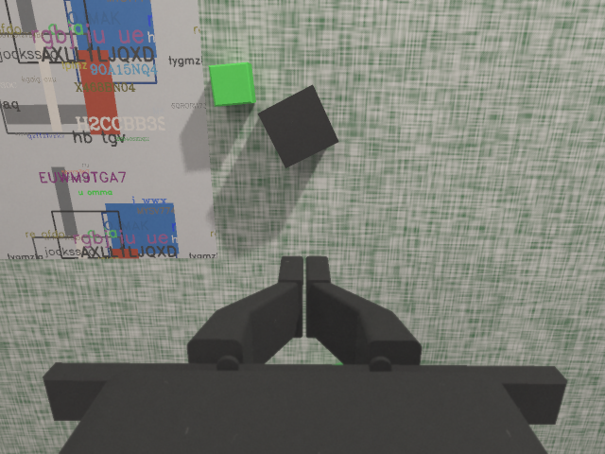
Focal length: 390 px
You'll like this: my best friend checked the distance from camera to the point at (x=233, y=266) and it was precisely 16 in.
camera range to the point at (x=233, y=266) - 16 in.
